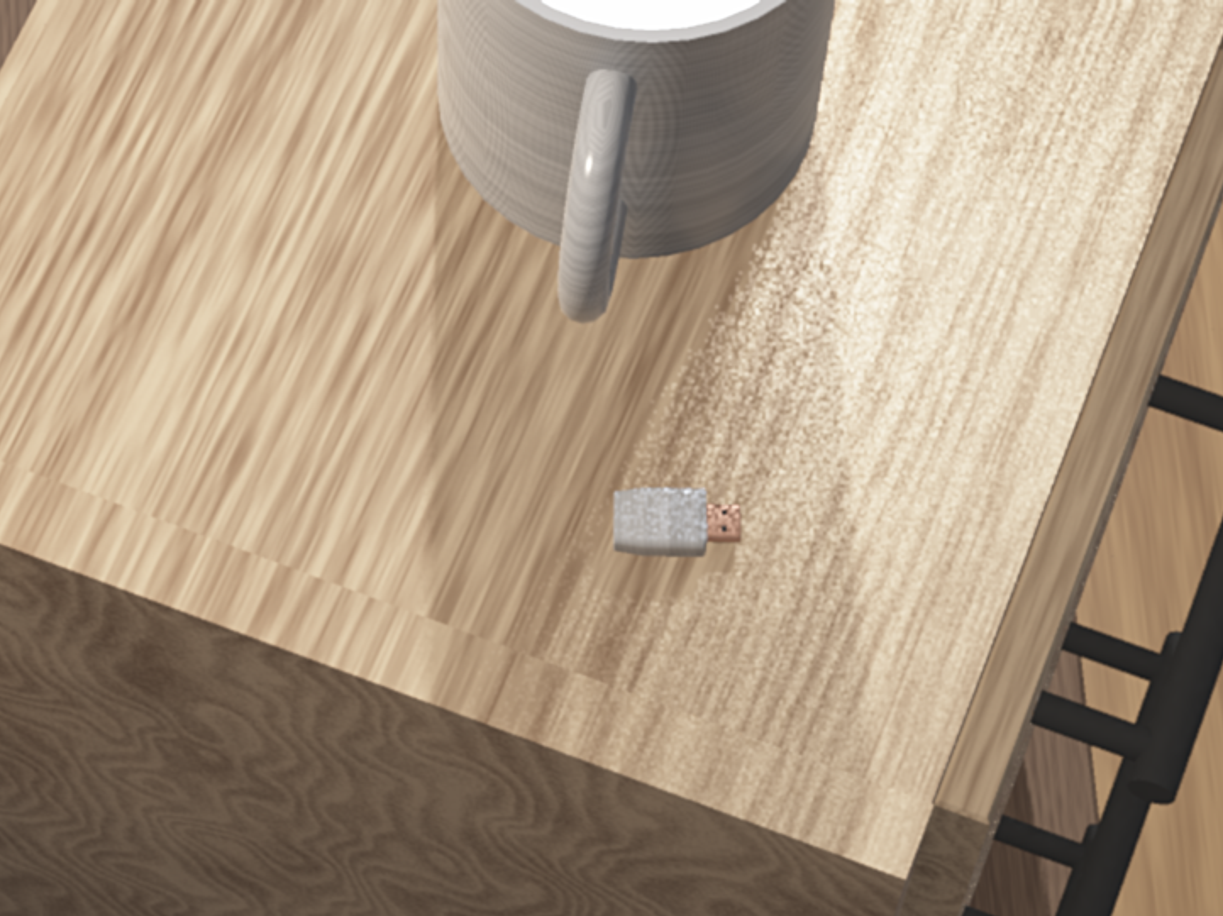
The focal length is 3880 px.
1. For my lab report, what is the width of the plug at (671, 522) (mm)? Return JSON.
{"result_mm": 14}
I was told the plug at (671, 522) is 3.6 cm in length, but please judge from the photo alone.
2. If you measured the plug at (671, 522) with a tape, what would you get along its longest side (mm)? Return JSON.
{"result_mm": 25}
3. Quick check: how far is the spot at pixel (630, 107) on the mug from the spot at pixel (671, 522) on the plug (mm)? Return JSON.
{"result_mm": 86}
